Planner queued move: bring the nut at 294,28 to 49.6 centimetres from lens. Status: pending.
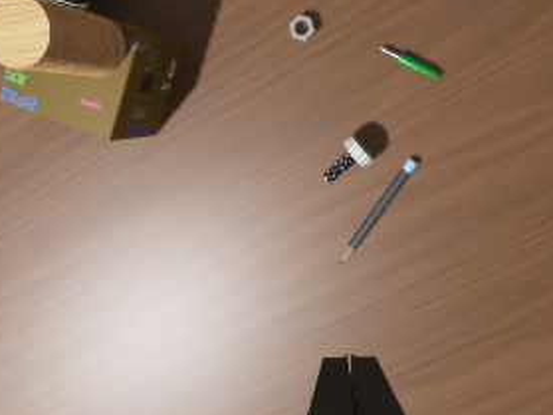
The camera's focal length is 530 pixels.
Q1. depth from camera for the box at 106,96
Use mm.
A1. 347

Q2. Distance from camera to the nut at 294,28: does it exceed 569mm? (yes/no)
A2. no

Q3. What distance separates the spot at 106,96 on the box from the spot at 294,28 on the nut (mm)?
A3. 135

